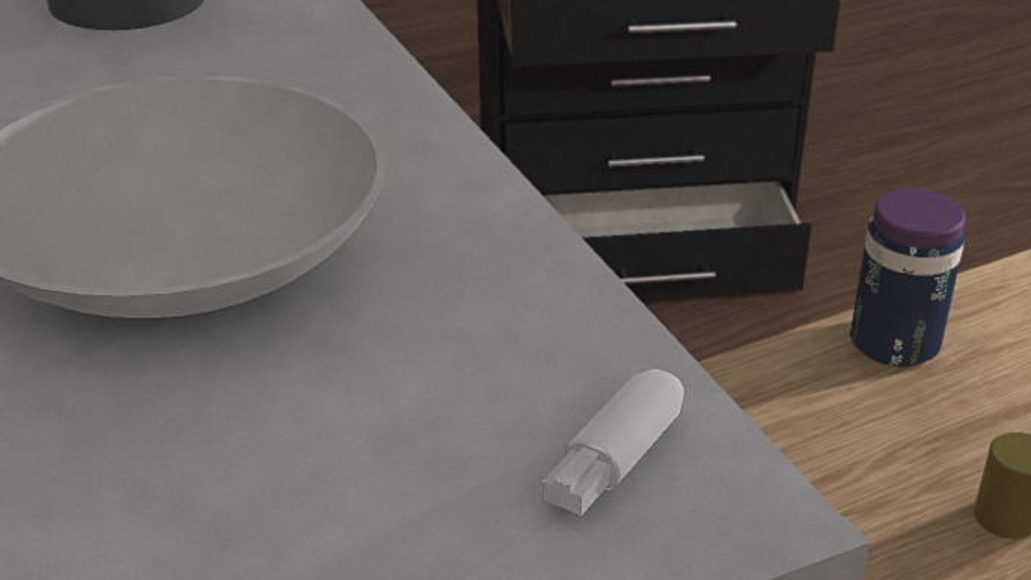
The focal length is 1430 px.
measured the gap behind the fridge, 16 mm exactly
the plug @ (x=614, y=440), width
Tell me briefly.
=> Around 16 mm, I'd say.
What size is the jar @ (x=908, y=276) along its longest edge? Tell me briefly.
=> Roughly 143 mm at its longest.
